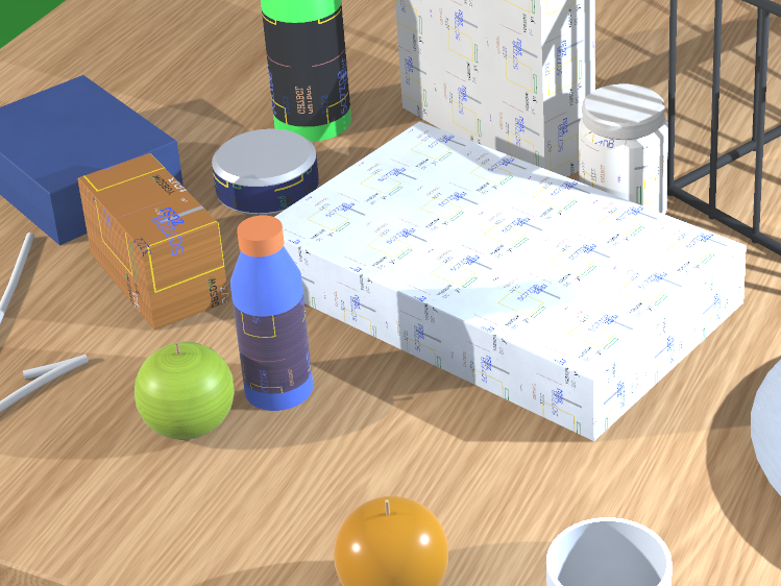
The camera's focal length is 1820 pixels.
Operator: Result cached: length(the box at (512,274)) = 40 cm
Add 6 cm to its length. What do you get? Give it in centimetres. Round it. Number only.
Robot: 46
